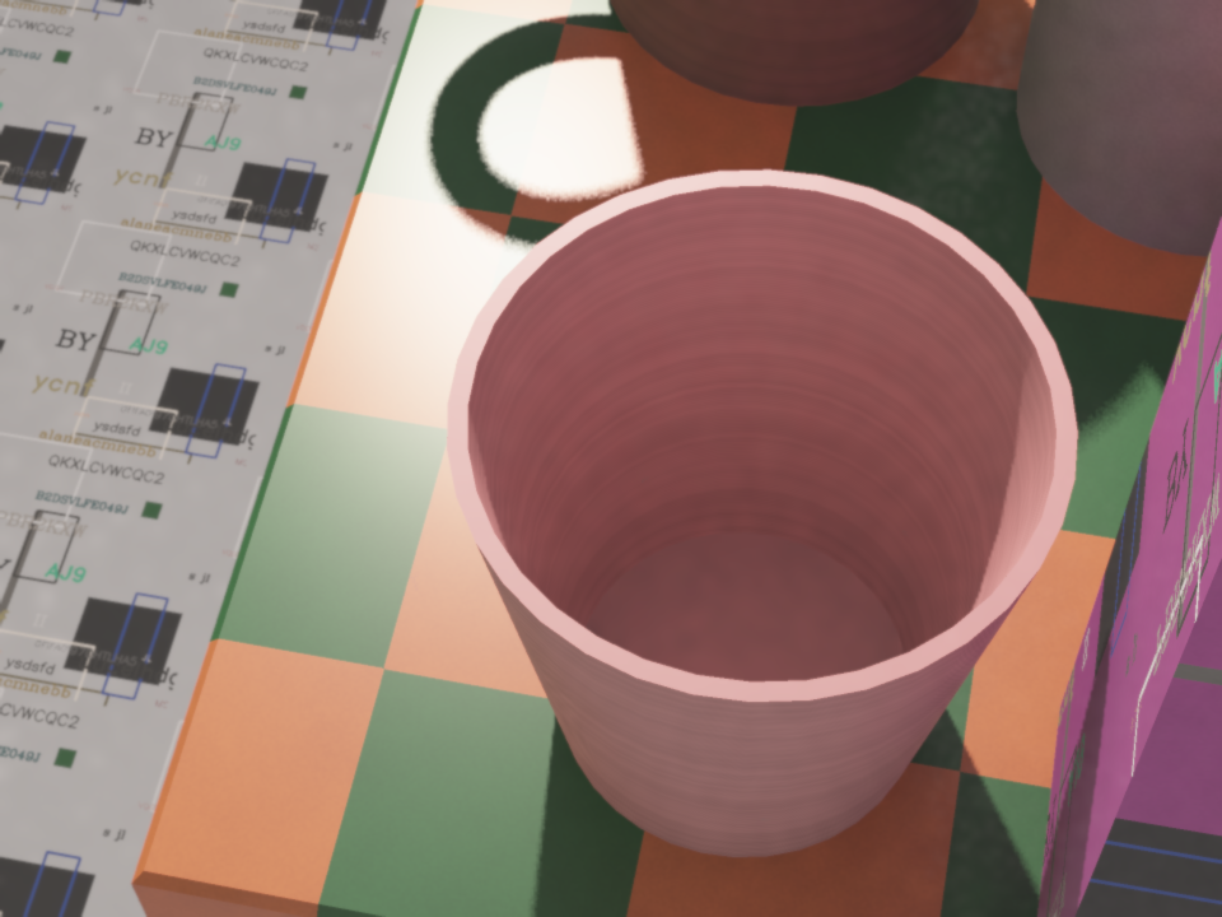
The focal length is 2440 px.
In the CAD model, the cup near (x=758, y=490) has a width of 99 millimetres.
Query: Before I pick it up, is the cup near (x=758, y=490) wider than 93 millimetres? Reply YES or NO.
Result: YES.
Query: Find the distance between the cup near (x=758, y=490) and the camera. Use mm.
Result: 478 millimetres.
